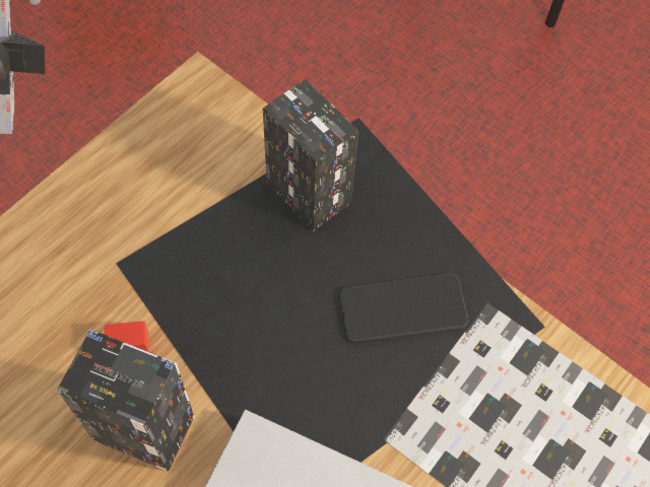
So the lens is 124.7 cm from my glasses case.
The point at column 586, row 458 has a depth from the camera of 102 cm.
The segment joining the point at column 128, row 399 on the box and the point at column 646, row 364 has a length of 145.8 cm.
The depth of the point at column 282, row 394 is 104.4 cm.
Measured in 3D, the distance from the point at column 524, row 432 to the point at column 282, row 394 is 27.3 cm.
